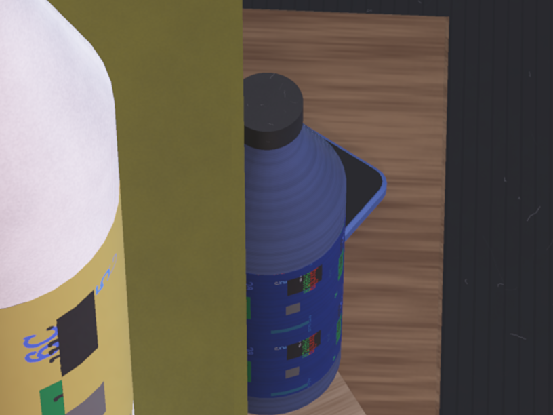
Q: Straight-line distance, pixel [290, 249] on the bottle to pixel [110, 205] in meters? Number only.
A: 0.542
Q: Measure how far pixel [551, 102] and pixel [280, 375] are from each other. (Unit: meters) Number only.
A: 1.105
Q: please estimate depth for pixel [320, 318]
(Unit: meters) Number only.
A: 1.501
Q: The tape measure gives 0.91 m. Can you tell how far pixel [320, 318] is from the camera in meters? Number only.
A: 0.91
